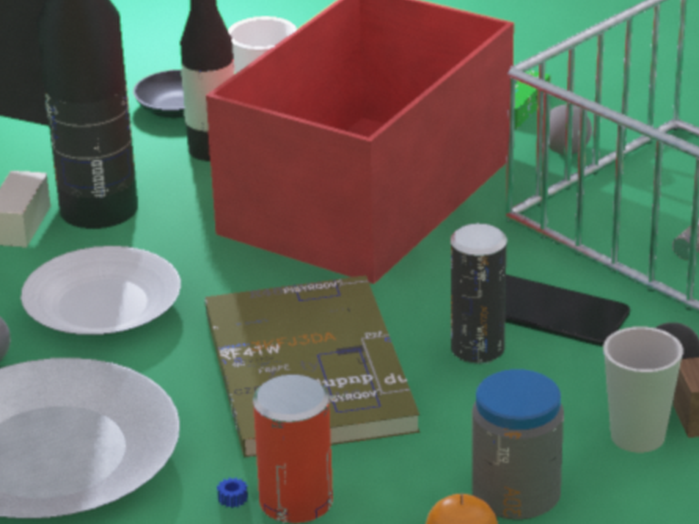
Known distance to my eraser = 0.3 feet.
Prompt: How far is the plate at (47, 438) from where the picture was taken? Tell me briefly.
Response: It's about 6.6 feet away.

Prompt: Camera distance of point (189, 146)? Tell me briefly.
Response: I'd estimate 8 feet.

